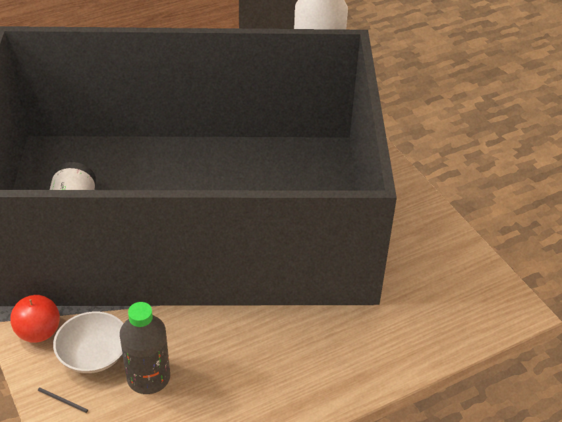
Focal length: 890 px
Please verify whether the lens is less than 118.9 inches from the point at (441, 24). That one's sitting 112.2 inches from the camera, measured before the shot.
yes
